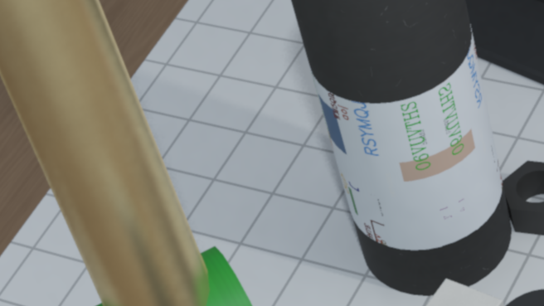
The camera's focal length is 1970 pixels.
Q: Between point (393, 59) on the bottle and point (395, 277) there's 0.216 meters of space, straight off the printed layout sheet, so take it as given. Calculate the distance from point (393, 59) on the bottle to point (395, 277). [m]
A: 0.216 meters
